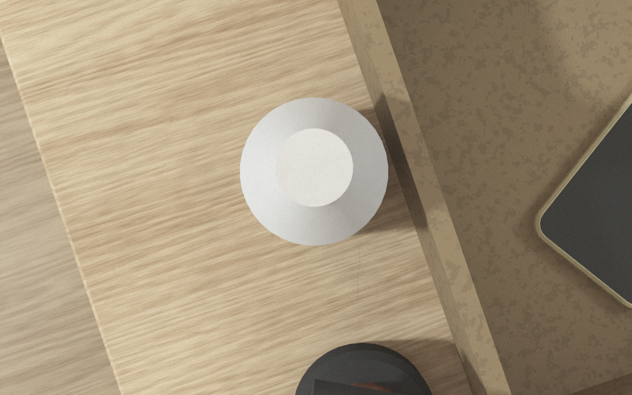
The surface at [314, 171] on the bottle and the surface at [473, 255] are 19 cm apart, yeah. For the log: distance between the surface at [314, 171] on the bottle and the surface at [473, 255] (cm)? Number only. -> 19
